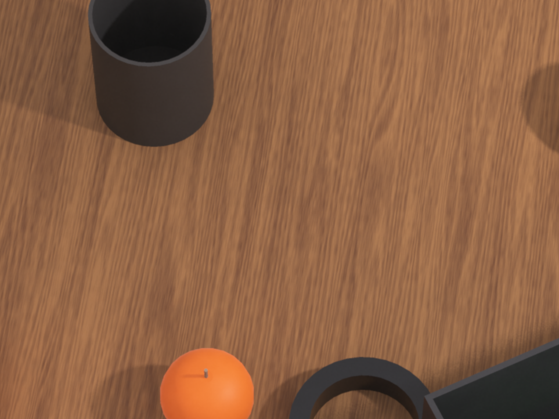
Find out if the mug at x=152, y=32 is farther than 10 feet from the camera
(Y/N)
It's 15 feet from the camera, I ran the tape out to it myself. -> Y
